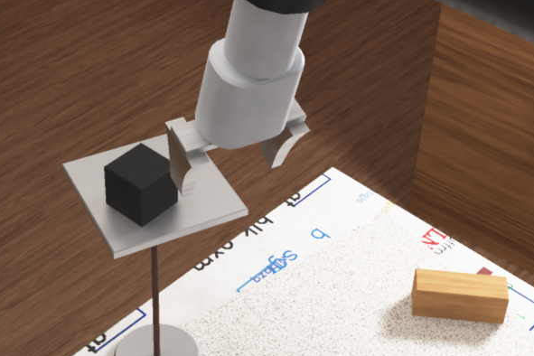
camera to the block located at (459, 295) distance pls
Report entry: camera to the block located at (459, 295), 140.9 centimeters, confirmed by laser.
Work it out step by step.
Depth = 140.9 cm (from the question)
There's nothing to calculate: the depth is 140.9 cm.
